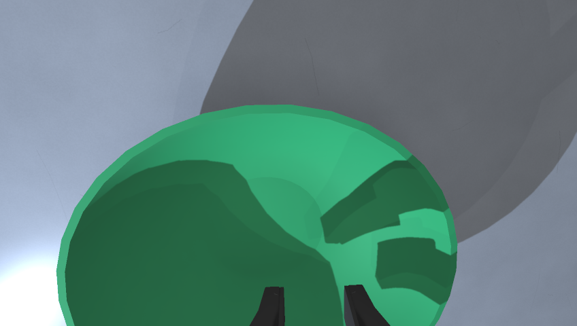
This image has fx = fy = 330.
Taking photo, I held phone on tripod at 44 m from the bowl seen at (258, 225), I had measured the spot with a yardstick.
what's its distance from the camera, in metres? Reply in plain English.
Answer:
That 44 m doesn't fit this picture. I'd estimate 0.19 m.
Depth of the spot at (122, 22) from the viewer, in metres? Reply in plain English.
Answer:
0.147 m from the camera.
